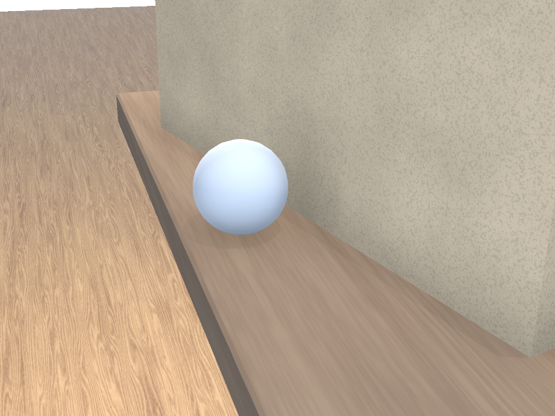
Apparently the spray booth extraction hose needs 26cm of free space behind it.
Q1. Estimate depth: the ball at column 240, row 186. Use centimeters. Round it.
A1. 47

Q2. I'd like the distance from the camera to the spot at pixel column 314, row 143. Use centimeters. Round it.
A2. 50

